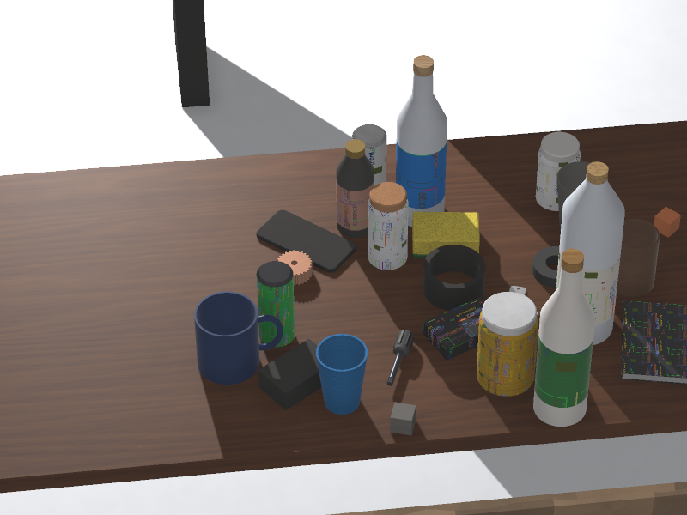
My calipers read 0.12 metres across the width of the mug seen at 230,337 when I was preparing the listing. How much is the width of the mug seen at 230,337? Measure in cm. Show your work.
Real size = 12.0 cm (as stated)
There's nothing to calculate: the width is 12.0 cm.
